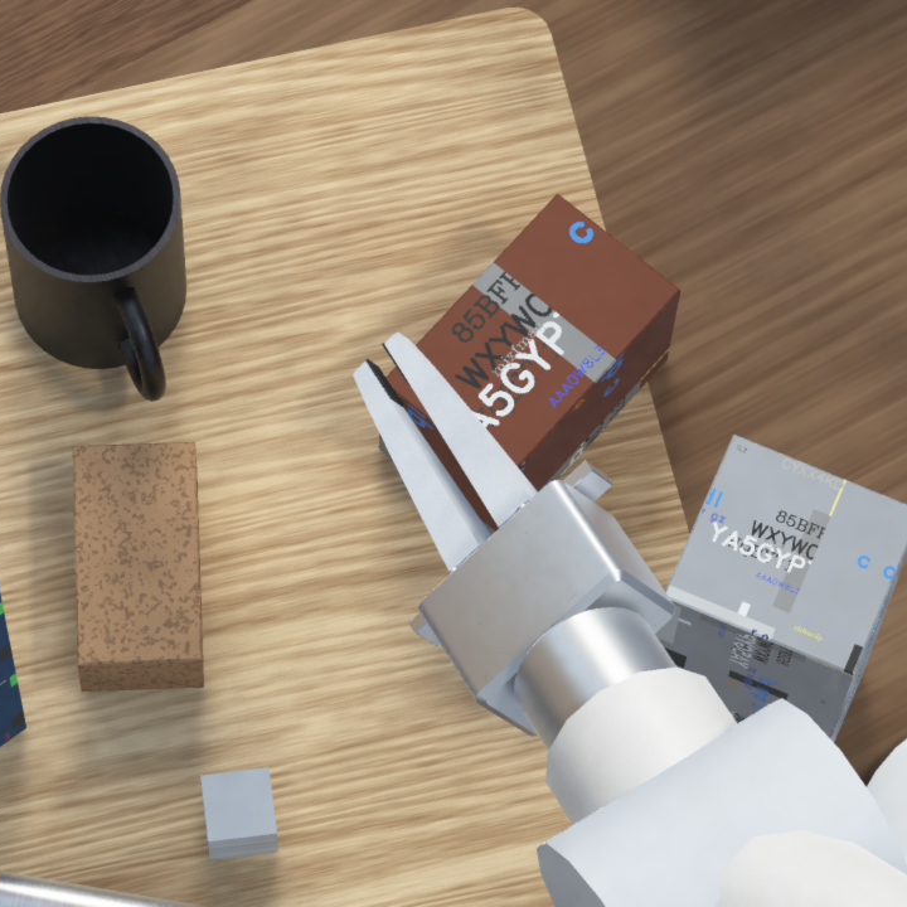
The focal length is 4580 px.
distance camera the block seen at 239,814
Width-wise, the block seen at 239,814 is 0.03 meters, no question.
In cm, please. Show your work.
Physical size = 3.0 cm (from the question)
Edges: (206, 817), (273, 809)
Size in pixels = √((273 − 206)² + (817 − 809)²) = 67 px
Distance from the camera = focal length × physical size / size in pixels = 4580 × 3.0 / 67 = 205.1 cm
